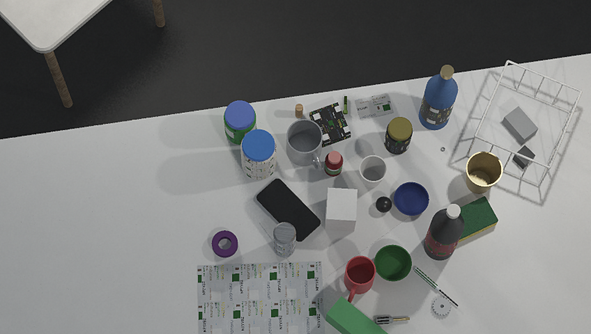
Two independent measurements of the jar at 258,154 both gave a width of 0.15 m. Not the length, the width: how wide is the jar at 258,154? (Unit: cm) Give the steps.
Real size = 15.0 cm (from the question)
So the width is 15.0 cm.
